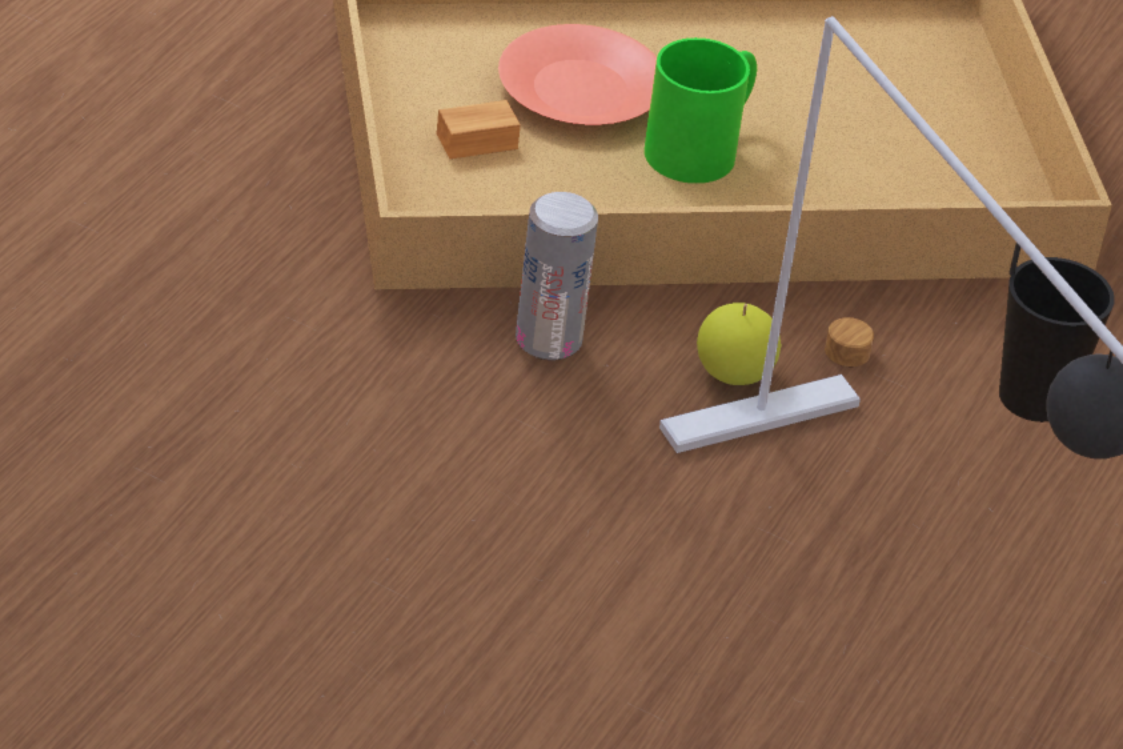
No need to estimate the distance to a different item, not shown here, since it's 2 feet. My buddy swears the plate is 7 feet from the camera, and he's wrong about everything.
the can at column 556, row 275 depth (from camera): 8 feet
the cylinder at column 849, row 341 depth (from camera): 8 feet
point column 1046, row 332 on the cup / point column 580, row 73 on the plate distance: 3 feet
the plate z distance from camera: 9 feet
